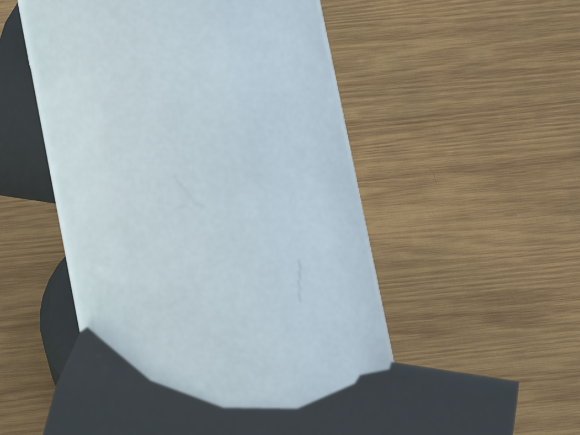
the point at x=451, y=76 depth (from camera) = 0.957 m
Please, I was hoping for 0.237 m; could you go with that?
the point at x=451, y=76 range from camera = 0.957 m
